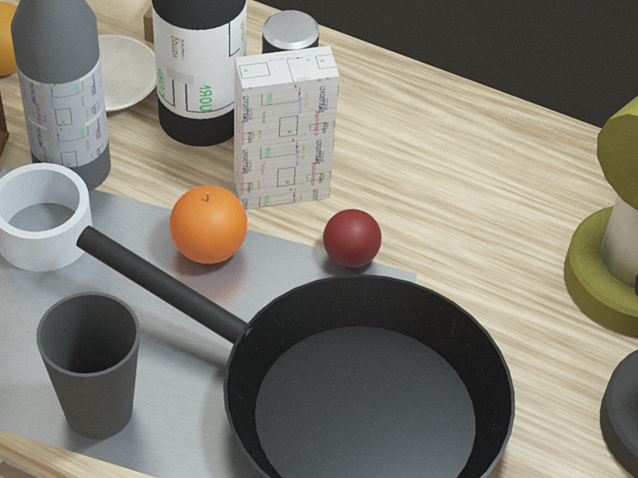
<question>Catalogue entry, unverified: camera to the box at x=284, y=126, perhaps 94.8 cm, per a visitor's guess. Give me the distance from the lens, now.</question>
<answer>Approximately 126 cm.</answer>
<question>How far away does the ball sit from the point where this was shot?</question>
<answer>Approximately 125.6 cm.</answer>
